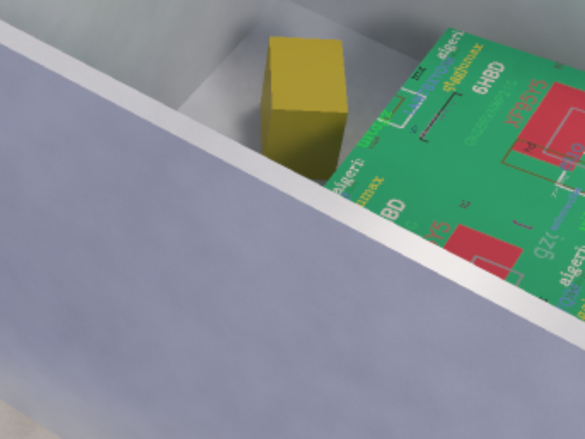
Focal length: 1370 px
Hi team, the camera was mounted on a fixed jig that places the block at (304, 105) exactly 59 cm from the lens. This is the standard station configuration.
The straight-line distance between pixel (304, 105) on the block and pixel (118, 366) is 17 cm.
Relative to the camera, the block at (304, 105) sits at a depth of 59 cm.
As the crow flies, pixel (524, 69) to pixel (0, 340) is 25 cm.
